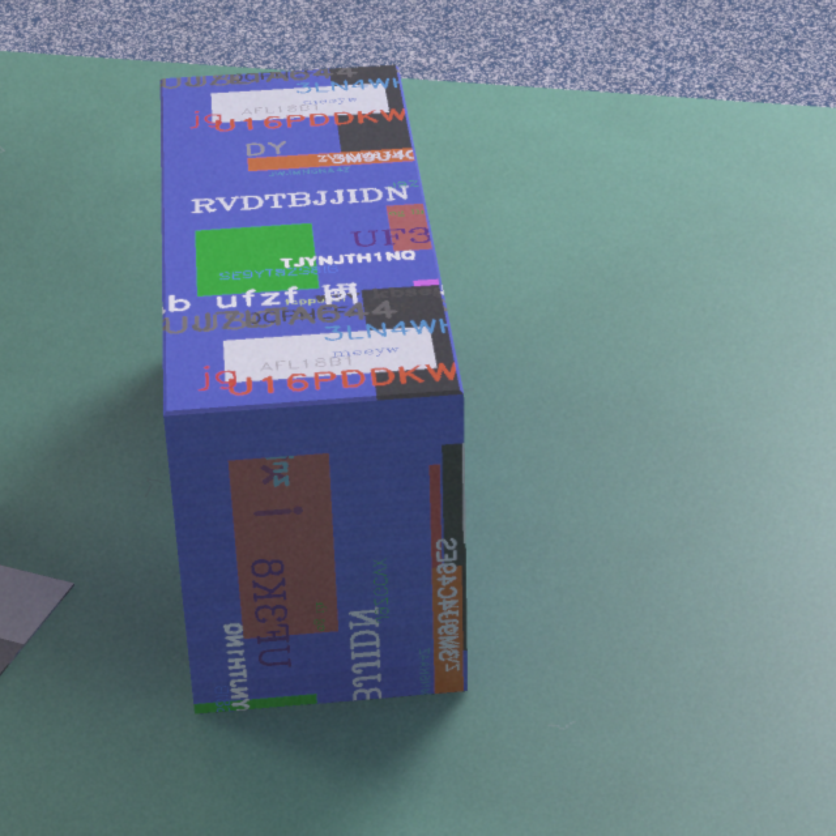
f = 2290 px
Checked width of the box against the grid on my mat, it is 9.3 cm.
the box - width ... 9.3 cm
